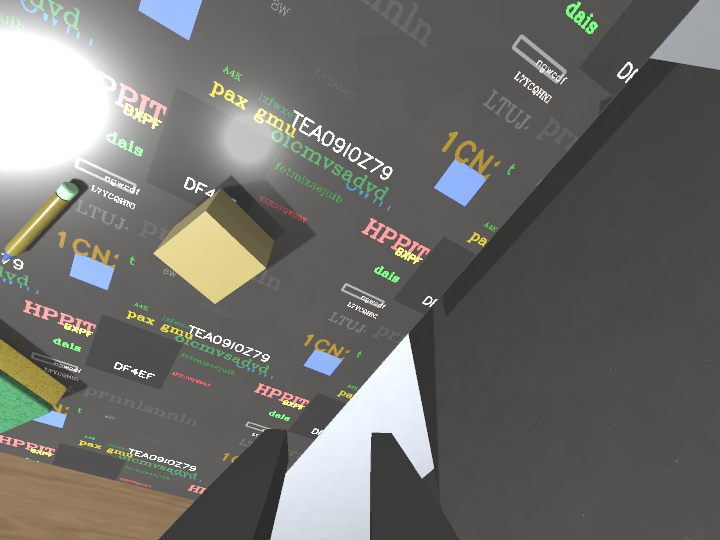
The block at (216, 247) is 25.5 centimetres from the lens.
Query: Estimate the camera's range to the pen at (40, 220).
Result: 27 centimetres.
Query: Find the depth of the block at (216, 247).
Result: 25.5 centimetres.
